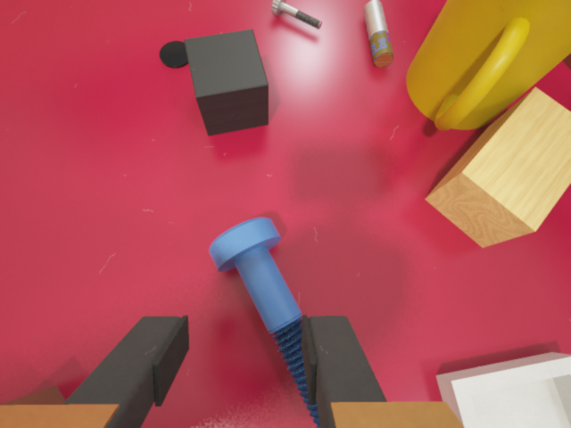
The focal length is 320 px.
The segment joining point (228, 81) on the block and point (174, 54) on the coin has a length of 8 cm.
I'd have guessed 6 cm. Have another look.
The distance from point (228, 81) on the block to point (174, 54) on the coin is 8 cm.
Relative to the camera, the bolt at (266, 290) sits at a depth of 16 cm.
